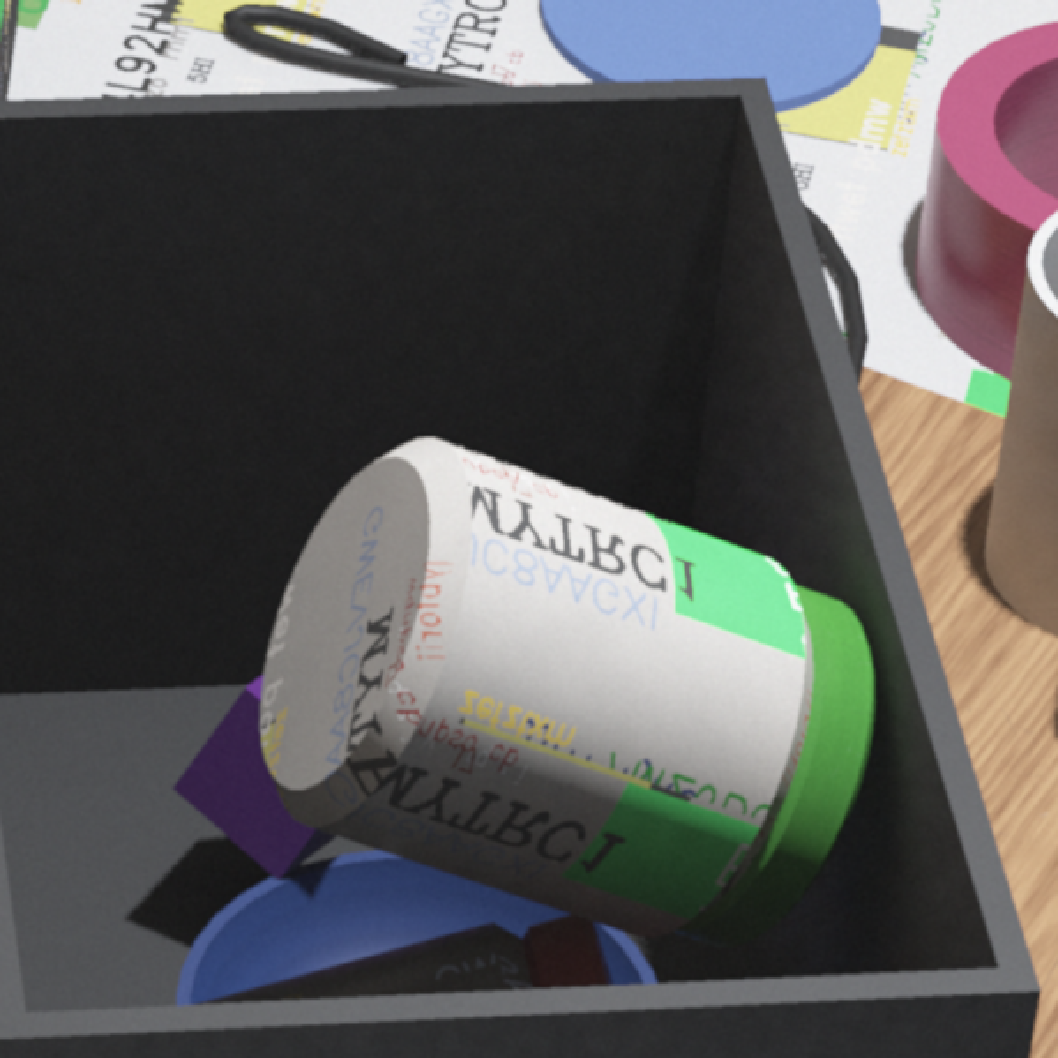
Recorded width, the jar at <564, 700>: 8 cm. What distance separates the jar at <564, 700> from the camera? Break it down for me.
Physical size ~ 8.0 cm (from the question)
Opposite edges: (505, 890), (632, 512)
Size in pixels = sqrt((632 - 505)**2 + (890 - 512)**2) = 399 px
Focal length ~ 6830 px
Distance = focal length * physical size / size in pixels = 6830 * 8.0 / 399 = 136.9 cm
